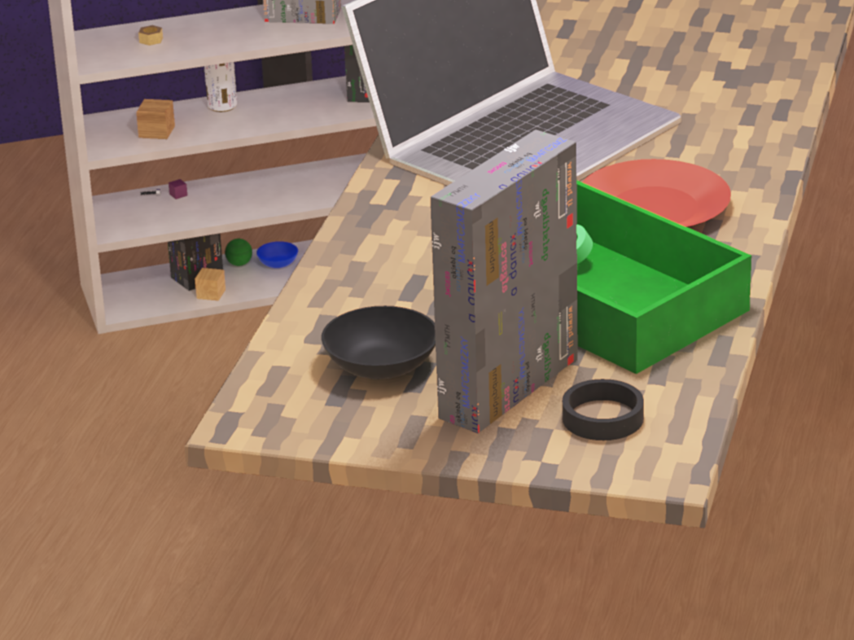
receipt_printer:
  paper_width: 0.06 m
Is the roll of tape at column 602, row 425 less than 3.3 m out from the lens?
yes
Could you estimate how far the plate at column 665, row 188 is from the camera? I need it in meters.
3.4 m, roughly.
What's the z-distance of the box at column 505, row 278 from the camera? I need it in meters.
Roughly 2.8 m.
